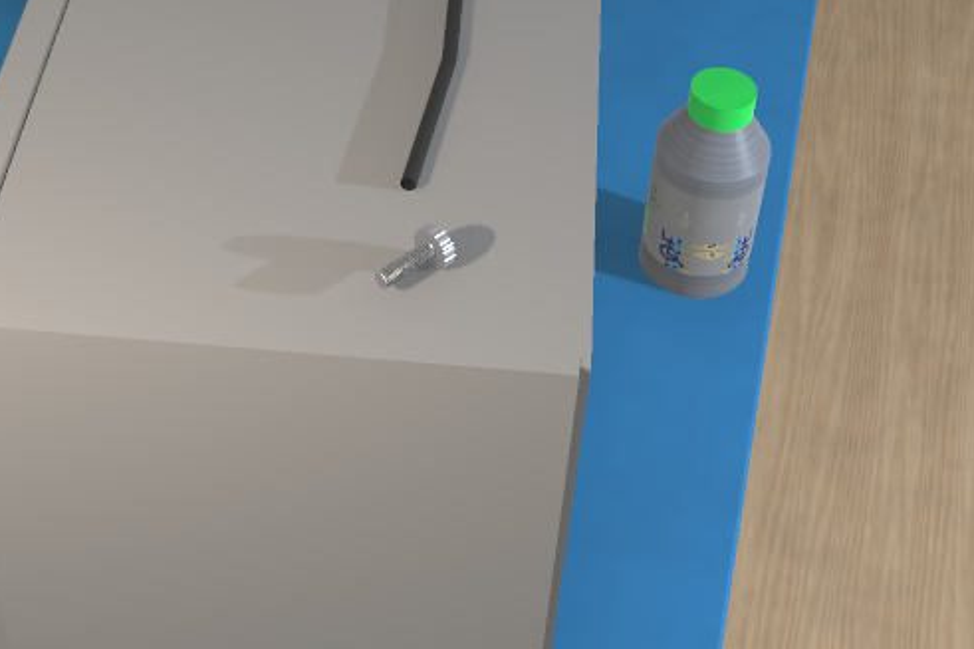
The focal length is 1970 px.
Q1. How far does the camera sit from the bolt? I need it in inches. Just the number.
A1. 24.1

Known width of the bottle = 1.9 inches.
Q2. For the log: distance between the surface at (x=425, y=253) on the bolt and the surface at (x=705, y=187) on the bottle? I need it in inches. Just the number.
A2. 11.1

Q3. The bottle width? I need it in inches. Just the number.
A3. 1.9

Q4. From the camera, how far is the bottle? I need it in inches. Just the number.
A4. 32.7

